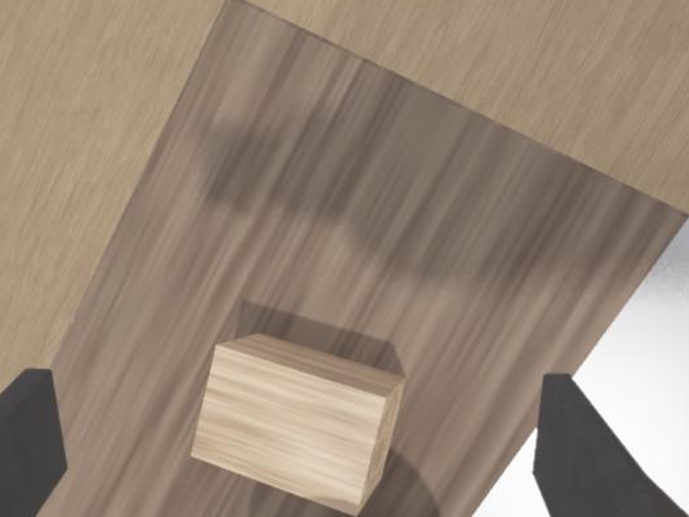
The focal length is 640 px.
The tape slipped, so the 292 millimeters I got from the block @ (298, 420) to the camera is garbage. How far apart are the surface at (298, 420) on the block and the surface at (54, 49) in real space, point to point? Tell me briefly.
Around 1264 millimeters, point to point.
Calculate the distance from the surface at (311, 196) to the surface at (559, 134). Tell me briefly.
roughly 835 millimeters
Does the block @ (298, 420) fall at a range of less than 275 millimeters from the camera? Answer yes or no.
yes
